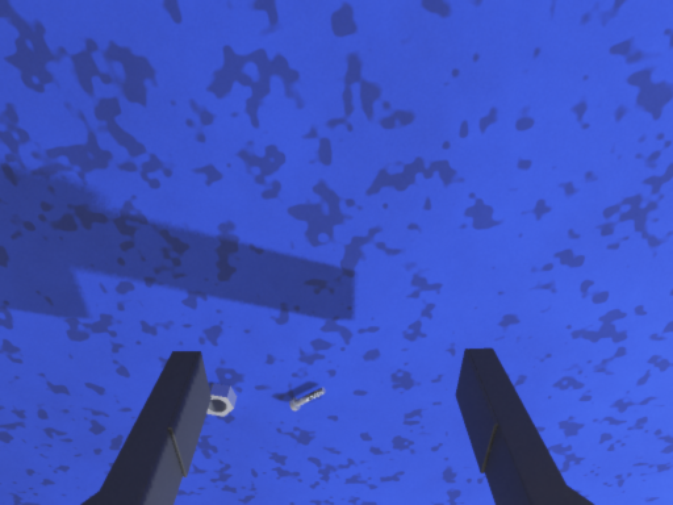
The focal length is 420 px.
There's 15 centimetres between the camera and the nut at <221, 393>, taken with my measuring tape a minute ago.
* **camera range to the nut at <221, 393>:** 15 centimetres
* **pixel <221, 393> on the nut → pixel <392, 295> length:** 7.2 centimetres
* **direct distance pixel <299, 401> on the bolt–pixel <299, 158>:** 9.1 centimetres
